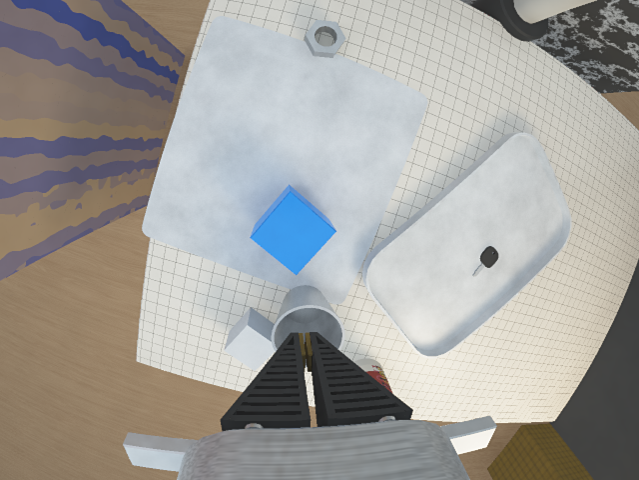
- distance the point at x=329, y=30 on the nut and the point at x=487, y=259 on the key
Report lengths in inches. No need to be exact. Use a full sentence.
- The Euclidean distance from the point at x=329, y=30 on the nut to the point at x=487, y=259 on the key measures 14 inches.
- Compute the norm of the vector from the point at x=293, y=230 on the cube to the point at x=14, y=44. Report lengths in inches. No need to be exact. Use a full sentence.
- The direct distance between the point at x=293, y=230 on the cube and the point at x=14, y=44 works out to 21 inches.
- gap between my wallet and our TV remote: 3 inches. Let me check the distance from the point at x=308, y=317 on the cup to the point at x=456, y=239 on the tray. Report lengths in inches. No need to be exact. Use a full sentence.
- The vector from the point at x=308, y=317 on the cup to the point at x=456, y=239 on the tray has a length of 9 inches.
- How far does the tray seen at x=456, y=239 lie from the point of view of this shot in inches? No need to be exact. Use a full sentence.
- The camera sees the tray seen at x=456, y=239 at a depth of 17 inches.
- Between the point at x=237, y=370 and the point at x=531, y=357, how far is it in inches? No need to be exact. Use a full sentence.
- Going straight from the point at x=531, y=357 to the point at x=237, y=370 covers 20 inches.
